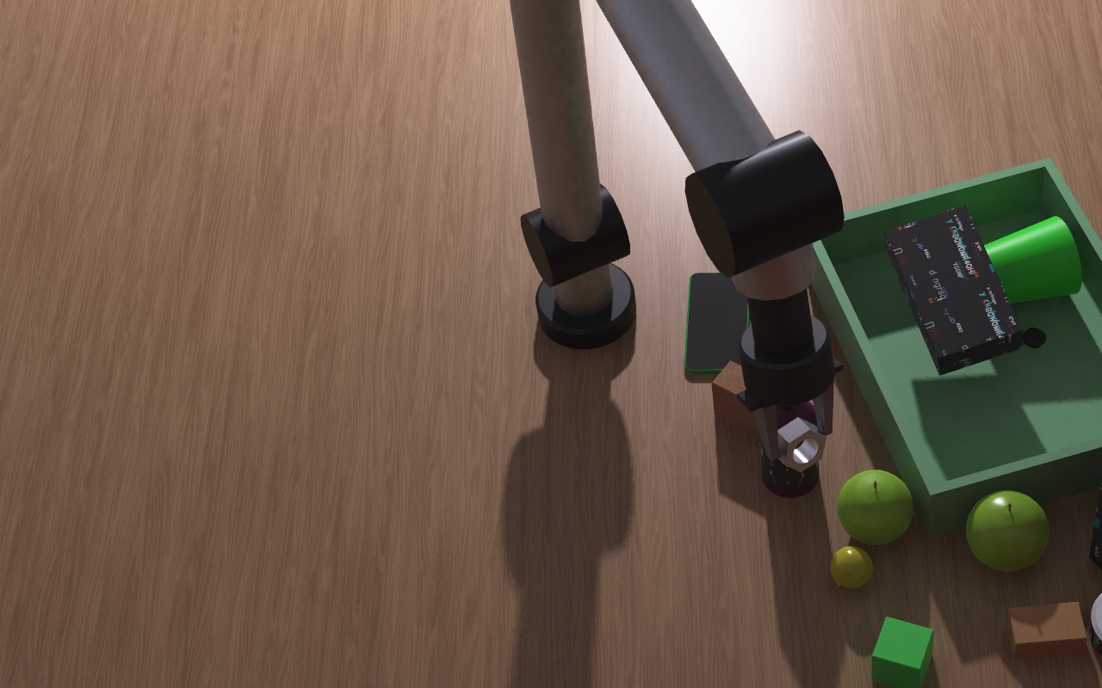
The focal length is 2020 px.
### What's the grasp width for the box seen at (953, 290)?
10 cm

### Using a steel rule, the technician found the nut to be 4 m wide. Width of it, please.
It looks closer to 4 cm, so I'd double-check that 4 m.

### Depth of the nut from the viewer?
176 cm

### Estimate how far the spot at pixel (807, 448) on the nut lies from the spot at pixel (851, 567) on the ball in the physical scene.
34 cm

